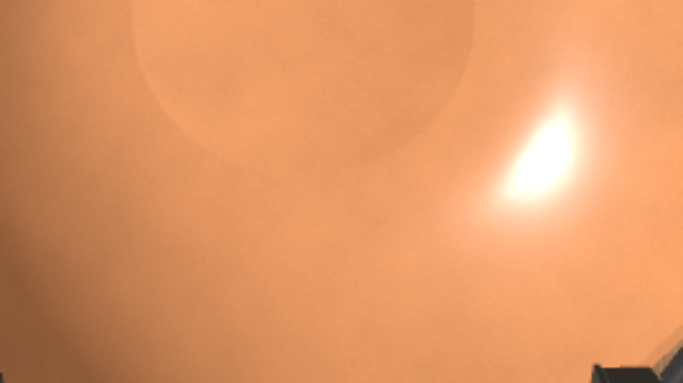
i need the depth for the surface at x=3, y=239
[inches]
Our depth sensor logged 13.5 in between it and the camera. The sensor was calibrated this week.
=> 13.5 in
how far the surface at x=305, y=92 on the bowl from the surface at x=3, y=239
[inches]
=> 4.2 in
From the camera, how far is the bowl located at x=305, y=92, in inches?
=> 14.1 in
